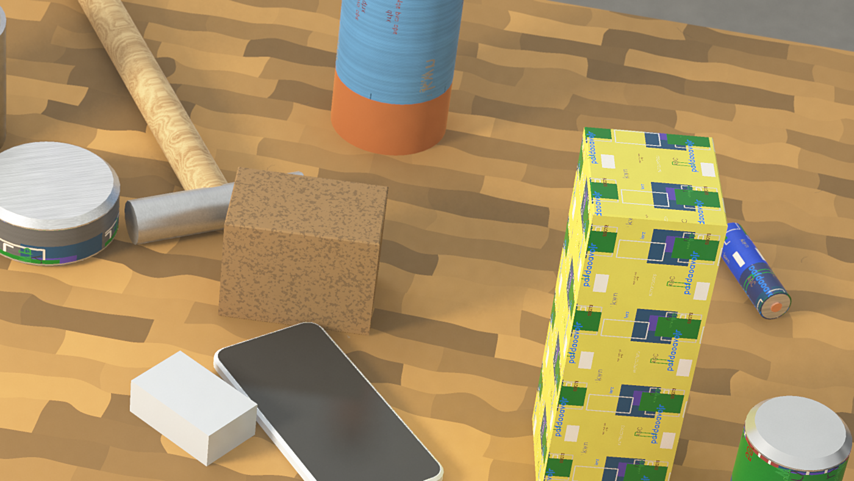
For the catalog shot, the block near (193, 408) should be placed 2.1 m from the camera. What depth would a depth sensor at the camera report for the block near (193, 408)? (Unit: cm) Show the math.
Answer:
Actual size ≈ 4.4 cm
Edges: (169, 439), (216, 375)
Size in the image = √((216 - 169)² + (439 - 375)²) = 79 px
Focal length ≈ 2430 px
Distance from the camera = focal length · actual size / size in the image = 2430 · 4.4 / 79 = 135.3 cm
